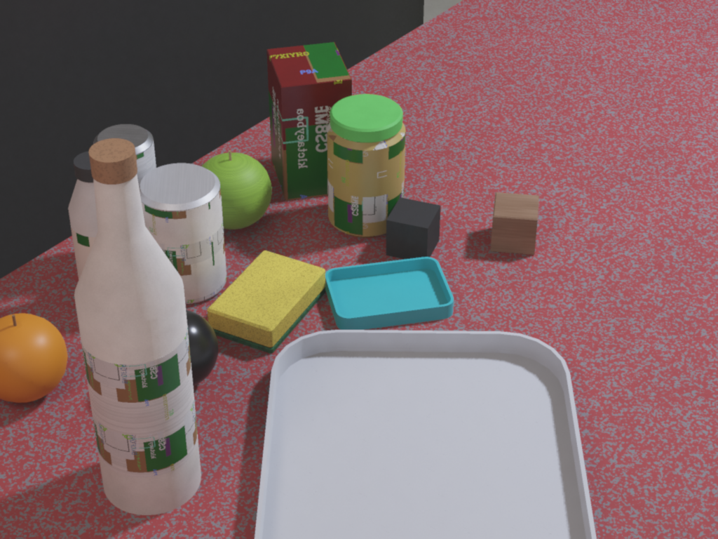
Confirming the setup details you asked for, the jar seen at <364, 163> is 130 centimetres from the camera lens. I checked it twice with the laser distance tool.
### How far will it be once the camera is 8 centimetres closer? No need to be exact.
122 centimetres.

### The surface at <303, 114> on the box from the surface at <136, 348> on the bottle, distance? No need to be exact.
45 centimetres.

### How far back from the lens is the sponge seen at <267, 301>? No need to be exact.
123 centimetres.

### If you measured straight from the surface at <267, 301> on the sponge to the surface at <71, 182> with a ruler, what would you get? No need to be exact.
57 centimetres.

